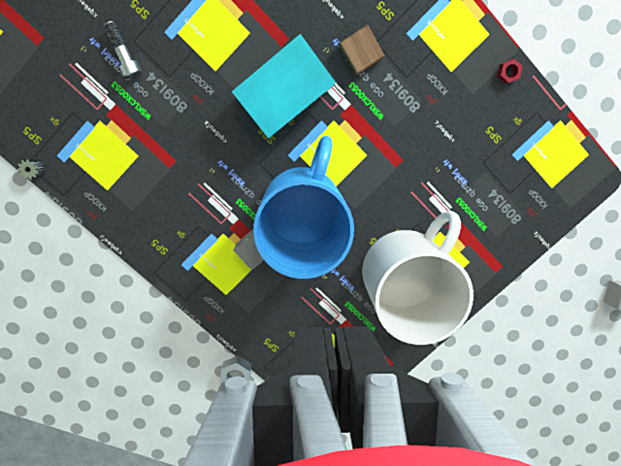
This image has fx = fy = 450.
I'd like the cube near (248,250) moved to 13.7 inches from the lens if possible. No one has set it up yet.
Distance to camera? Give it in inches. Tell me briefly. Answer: 18 inches or so.
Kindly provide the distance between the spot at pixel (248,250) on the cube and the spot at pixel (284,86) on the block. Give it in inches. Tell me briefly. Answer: approx 6.4 inches
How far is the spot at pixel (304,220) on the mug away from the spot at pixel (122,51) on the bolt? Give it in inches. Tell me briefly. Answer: Straight line: 9.3 inches.
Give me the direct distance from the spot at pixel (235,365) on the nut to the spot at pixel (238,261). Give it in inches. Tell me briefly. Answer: 4.6 inches
